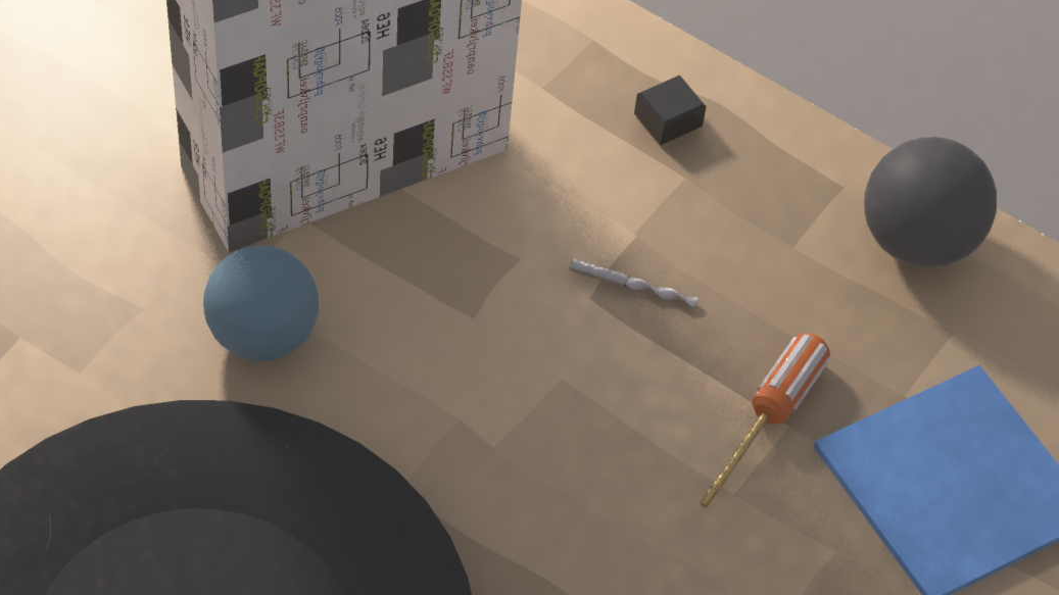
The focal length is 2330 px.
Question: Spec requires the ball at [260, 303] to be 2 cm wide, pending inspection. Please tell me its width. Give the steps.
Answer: Depth ≈ 113.1 cm
Opposite edges: (203, 303), (318, 303)
Size in pixels = 318 − 203 = 115 px
True size = depth × size in pixels ÷ focal length = 113.1 × 115 ÷ 2330 = 5.6 cm
